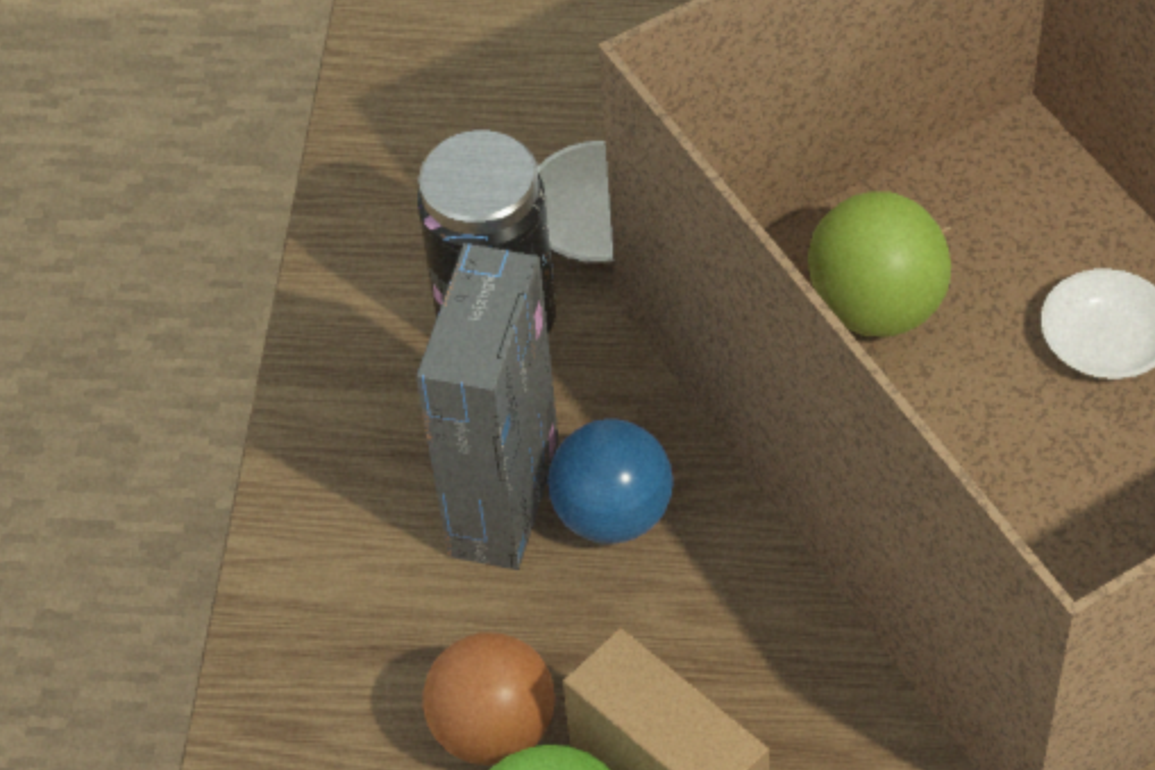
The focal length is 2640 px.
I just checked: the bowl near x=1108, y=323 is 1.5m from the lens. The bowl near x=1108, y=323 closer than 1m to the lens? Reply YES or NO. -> NO.
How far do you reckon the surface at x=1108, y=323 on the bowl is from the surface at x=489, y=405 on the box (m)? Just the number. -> 0.4
